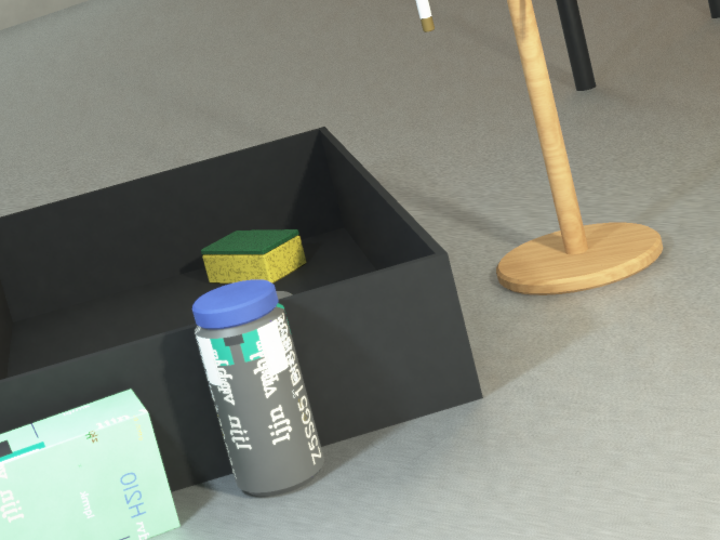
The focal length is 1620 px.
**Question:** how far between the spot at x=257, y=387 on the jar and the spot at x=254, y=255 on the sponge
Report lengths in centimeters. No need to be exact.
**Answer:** 54

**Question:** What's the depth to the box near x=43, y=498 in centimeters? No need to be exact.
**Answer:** 113

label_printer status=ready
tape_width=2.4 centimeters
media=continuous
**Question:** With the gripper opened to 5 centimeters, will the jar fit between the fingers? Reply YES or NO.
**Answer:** NO

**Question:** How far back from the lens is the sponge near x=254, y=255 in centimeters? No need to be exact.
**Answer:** 169

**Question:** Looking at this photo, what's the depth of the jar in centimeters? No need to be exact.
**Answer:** 116

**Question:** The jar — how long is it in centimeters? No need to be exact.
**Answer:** 15

